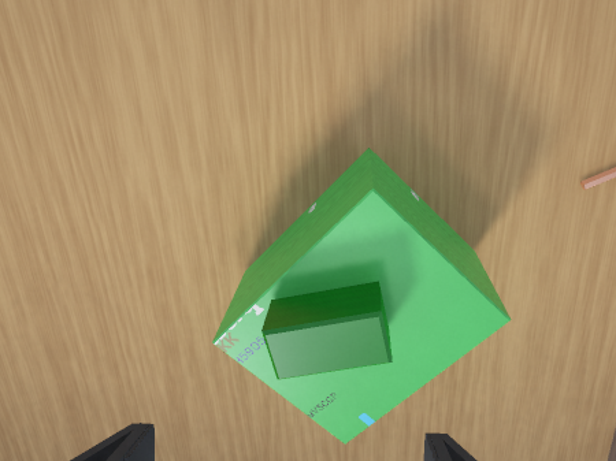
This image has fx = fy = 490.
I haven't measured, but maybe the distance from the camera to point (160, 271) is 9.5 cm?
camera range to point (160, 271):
31 cm
